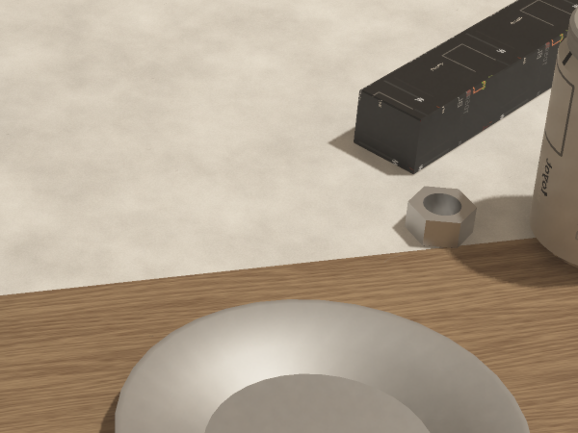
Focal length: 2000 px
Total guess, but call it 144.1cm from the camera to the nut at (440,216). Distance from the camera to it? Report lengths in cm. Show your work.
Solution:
Physical size ≈ 3.6 cm
Endpoints: (407, 213), (474, 220)
Size in pixels = sqrt((474 - 407)^2 + (220 - 213)^2) = 67 px
Depth = focal length * physical size / size in pixels = 2000 * 3.6 / 67 = 107.5 cm
